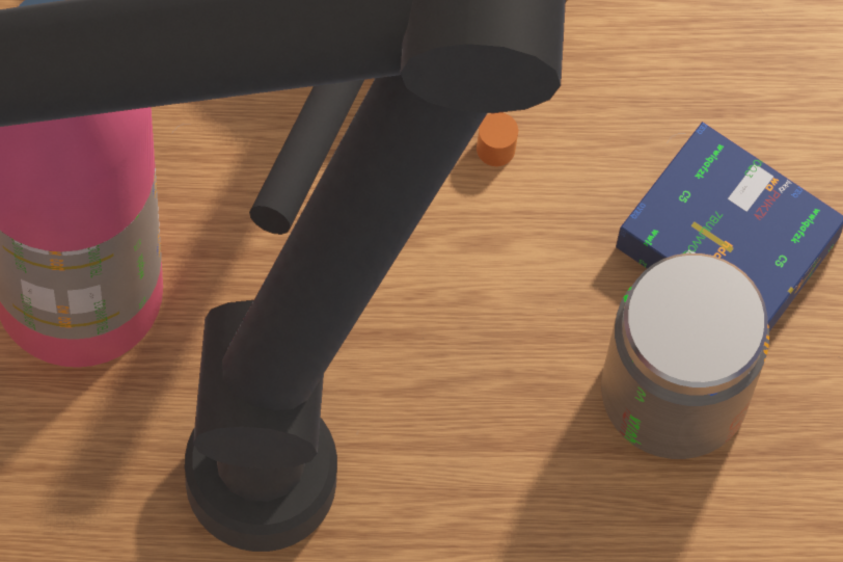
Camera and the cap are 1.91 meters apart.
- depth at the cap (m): 1.91
